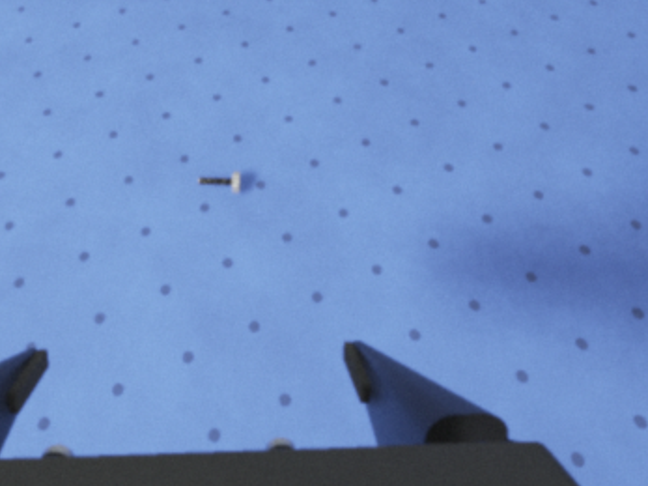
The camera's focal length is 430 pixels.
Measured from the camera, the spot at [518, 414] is 342 mm away.
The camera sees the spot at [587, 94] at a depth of 447 mm.
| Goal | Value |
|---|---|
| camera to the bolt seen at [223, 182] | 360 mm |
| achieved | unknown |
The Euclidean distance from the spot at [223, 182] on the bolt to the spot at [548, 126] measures 307 mm.
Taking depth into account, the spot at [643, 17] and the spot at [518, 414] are 441 mm apart.
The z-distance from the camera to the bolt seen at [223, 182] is 351 mm.
